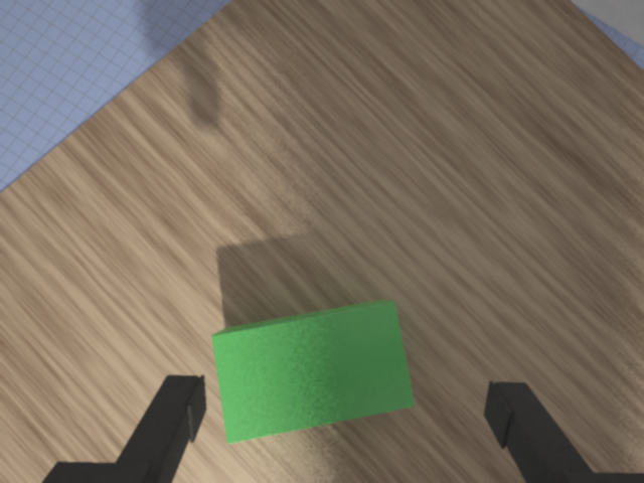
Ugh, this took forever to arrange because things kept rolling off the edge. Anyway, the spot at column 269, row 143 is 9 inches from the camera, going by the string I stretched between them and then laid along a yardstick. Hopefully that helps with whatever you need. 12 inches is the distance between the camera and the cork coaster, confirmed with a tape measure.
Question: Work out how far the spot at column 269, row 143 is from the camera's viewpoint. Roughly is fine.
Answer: 9 inches

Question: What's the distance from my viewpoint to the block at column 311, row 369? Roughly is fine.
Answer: 7 inches

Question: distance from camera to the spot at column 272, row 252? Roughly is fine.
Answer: 9 inches

